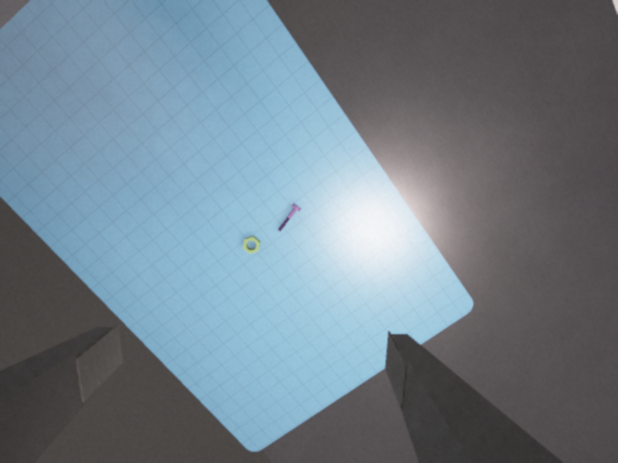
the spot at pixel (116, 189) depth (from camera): 14 in
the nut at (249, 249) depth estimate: 14.4 in
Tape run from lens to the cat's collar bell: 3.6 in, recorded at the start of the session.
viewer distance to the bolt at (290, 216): 14 in
